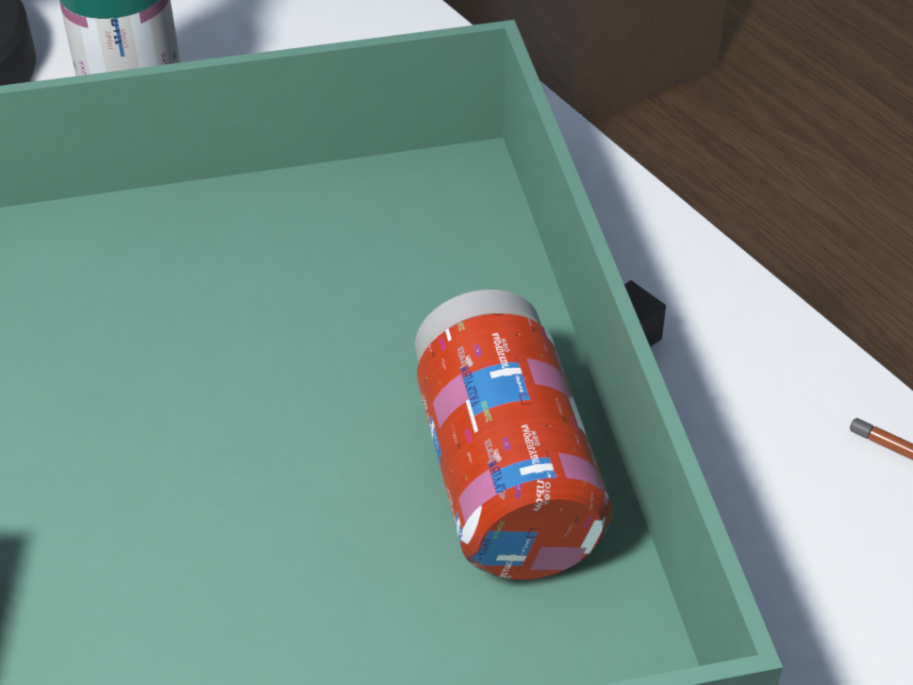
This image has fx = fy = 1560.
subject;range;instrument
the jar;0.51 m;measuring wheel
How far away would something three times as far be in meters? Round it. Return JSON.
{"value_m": 1.53}

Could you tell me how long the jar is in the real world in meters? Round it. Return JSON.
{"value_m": 0.1}

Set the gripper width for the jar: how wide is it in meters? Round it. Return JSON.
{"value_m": 0.05}

